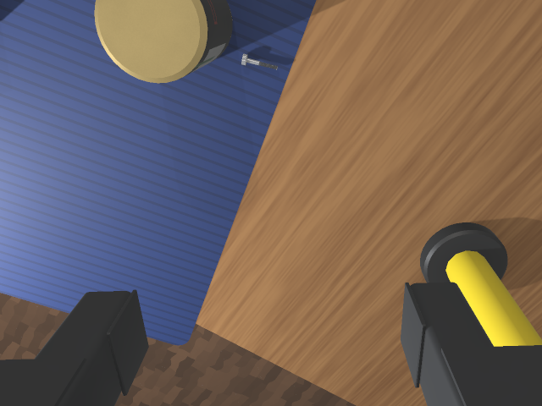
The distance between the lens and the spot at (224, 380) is 153.5cm.
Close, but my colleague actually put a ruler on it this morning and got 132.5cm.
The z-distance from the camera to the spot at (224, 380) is 132.5cm.
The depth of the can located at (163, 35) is 24.8cm.
